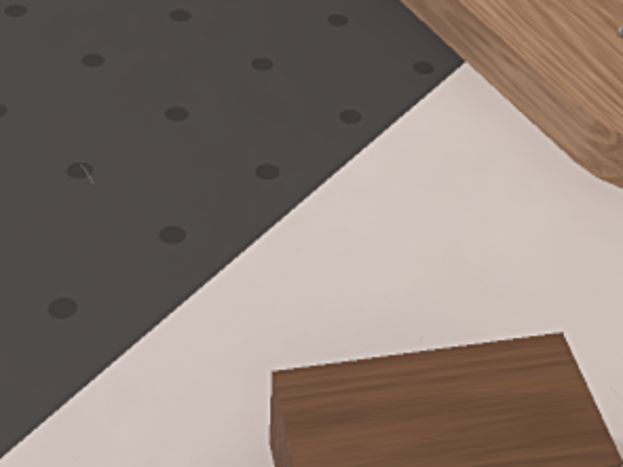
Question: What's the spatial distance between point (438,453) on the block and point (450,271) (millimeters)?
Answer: ~123 mm

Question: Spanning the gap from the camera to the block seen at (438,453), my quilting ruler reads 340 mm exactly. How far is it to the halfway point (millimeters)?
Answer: 170 mm

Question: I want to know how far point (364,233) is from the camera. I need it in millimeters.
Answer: ~465 mm

